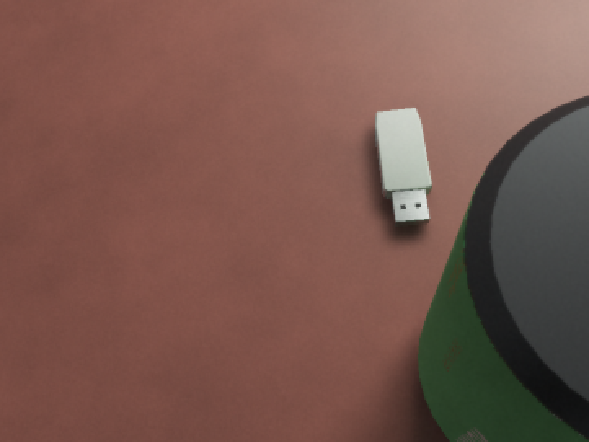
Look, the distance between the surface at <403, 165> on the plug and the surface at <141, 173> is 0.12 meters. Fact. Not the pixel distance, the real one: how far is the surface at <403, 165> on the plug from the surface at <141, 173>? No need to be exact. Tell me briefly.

Using the given value, 0.12 meters.

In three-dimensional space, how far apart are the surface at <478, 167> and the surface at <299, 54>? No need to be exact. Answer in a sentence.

I get 0.1 meters.

